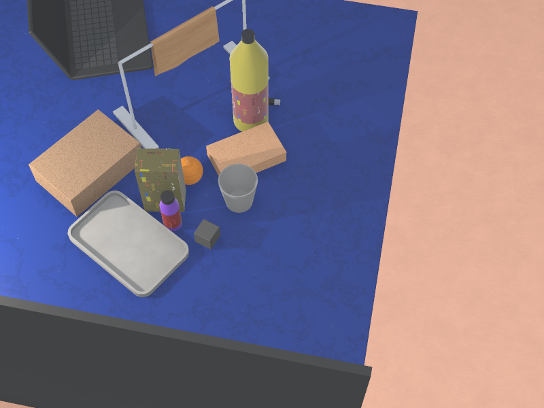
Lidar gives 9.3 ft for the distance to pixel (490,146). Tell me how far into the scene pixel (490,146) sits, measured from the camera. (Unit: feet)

9.3

